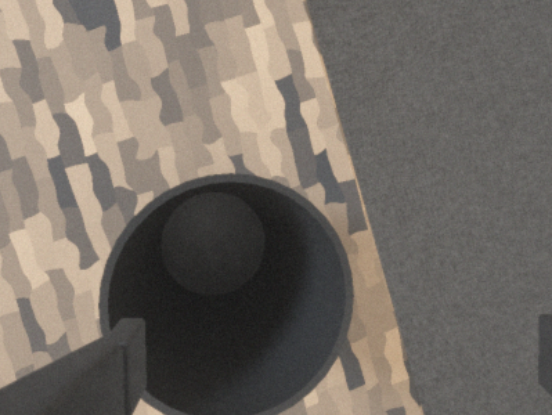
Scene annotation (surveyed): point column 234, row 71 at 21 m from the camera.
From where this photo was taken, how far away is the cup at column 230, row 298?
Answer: 0.303 m
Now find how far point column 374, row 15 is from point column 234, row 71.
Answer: 1.026 m
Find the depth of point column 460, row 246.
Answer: 1.326 m
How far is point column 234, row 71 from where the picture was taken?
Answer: It looks closer to 0.3 m, so I'd double-check that 21 m.
